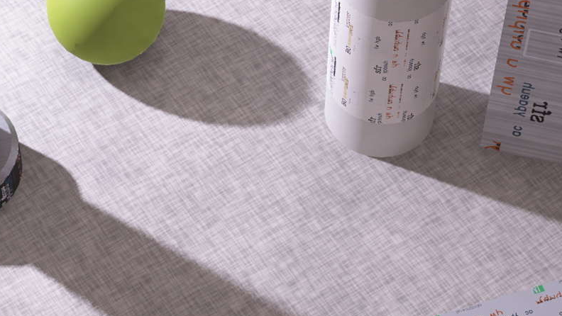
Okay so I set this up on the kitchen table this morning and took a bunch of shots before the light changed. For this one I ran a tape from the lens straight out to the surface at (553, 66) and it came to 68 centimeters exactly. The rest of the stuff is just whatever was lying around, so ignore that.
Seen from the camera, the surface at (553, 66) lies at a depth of 68 centimeters.
